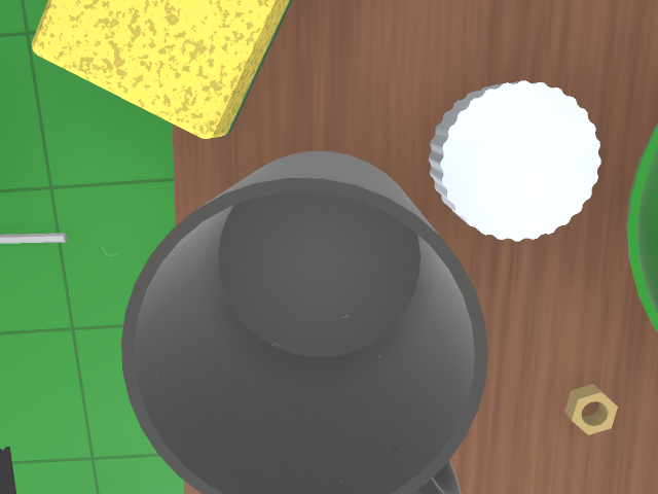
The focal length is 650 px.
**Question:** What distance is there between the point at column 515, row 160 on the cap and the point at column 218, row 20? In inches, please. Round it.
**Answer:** 4

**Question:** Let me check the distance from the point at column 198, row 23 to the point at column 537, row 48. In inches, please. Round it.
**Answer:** 5

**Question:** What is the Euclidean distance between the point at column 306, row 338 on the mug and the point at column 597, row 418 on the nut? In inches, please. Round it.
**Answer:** 5

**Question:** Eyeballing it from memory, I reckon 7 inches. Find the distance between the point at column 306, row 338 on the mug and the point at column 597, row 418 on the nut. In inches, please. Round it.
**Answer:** 5

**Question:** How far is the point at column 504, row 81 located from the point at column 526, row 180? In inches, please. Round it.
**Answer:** 2

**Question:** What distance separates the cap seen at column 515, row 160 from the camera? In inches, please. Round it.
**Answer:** 8

